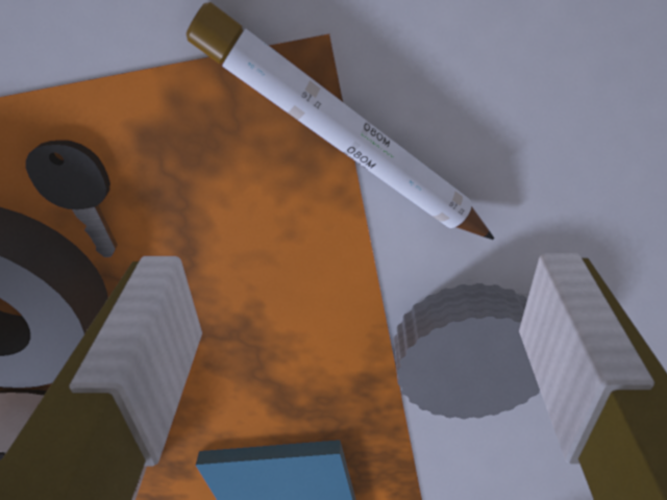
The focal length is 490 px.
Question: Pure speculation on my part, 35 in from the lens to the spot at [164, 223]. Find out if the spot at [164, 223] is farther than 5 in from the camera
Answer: Yes

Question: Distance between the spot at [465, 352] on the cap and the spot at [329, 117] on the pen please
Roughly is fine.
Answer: 4 in

